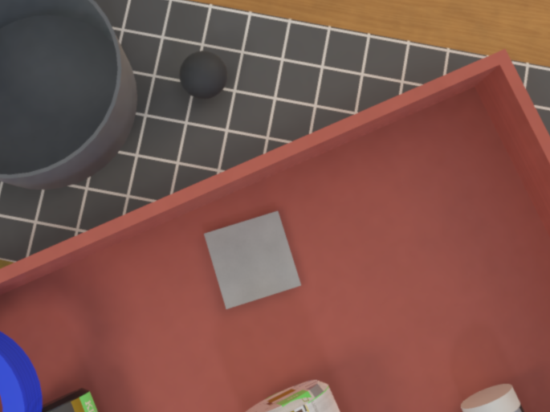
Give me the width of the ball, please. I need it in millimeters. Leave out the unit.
41
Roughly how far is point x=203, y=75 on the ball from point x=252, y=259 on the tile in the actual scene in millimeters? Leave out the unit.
166
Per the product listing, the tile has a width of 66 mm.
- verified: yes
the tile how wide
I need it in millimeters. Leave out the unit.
66
